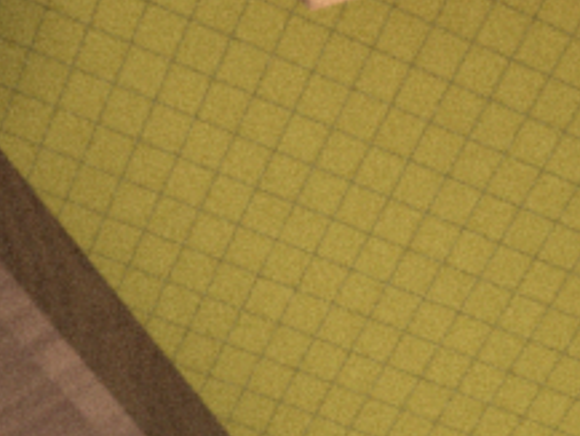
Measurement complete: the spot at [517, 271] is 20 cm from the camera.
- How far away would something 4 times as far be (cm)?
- 80 cm
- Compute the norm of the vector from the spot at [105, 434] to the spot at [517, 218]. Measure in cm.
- About 9.5 cm
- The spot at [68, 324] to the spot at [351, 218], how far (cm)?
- About 6.5 cm
